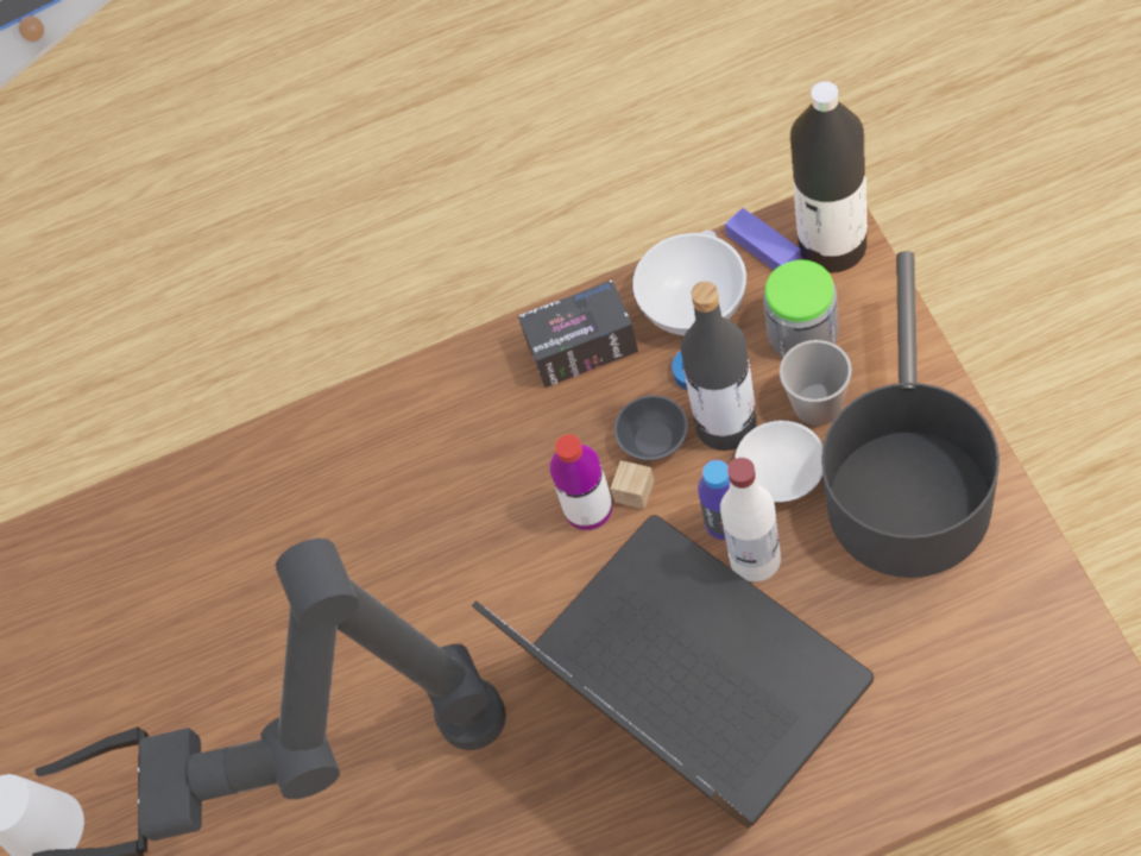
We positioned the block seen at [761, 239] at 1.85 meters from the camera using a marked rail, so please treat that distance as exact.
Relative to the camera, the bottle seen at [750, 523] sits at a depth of 1.6 meters.
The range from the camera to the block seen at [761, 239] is 1.85 meters.
